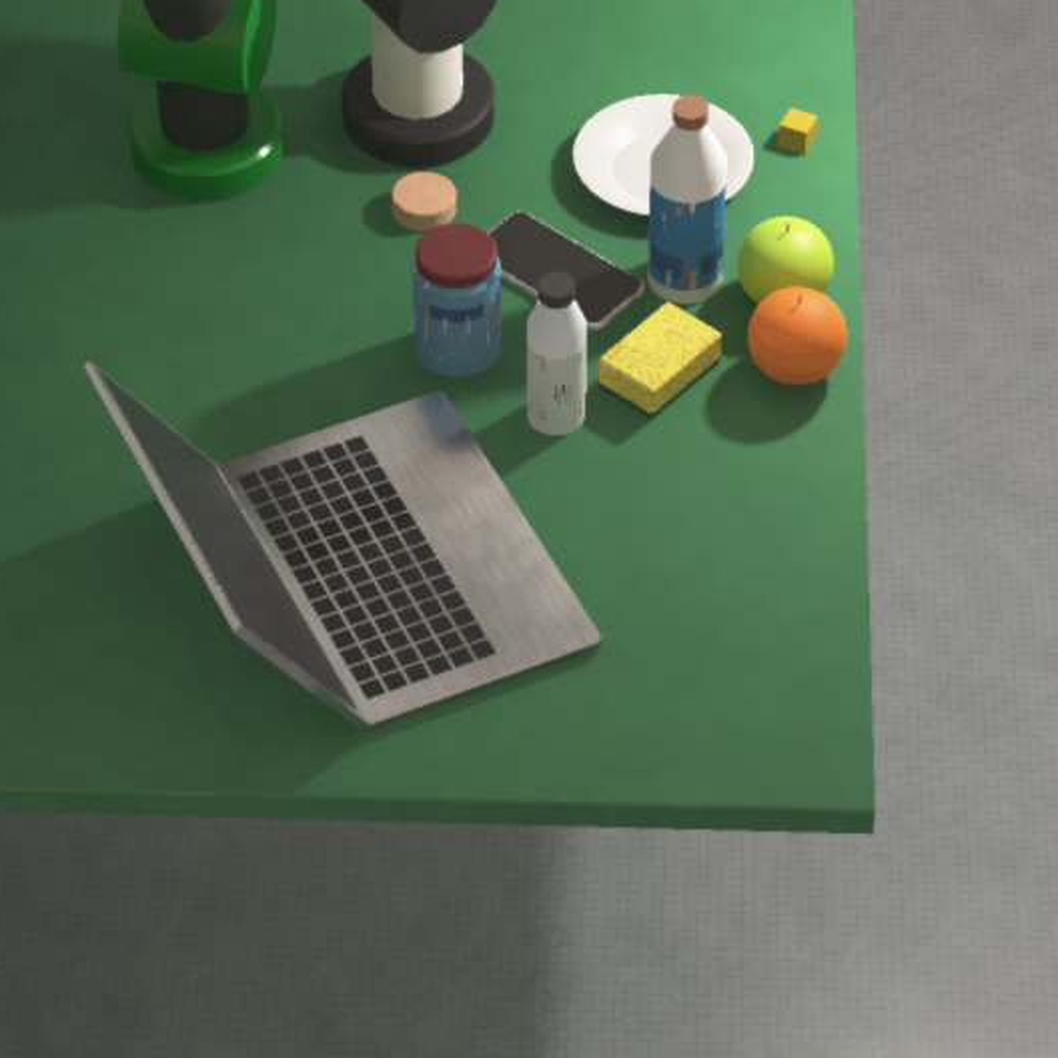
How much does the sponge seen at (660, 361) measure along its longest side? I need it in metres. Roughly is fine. 0.1 m
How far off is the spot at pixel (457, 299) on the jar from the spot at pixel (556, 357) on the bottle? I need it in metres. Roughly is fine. 0.1 m
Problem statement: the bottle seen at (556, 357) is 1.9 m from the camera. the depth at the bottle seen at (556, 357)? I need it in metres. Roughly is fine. 1.9 m
